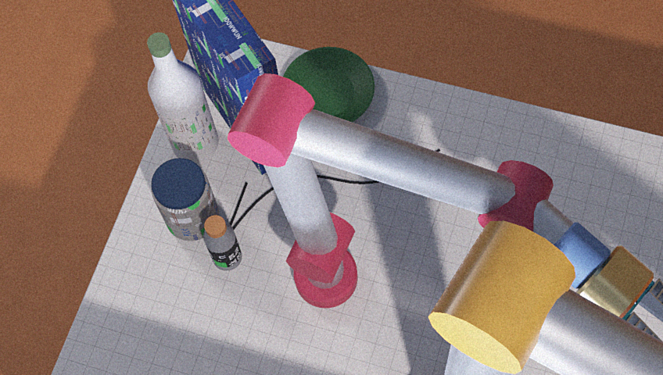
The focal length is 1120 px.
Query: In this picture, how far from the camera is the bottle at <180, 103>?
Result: 1.6 metres
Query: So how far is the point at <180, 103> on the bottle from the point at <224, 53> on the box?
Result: 0.14 metres
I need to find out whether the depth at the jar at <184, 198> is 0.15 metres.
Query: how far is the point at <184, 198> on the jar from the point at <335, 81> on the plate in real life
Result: 0.36 metres
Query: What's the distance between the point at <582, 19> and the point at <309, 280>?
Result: 1.21 metres
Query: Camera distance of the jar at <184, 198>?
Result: 1.6 metres
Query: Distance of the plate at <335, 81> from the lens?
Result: 1.82 metres
